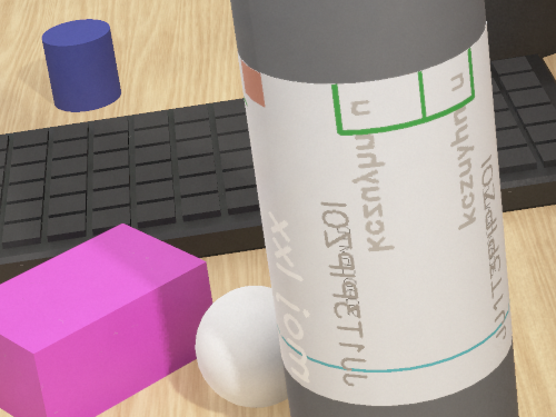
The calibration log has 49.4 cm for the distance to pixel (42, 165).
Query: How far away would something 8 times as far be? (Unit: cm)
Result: 395.2 cm.
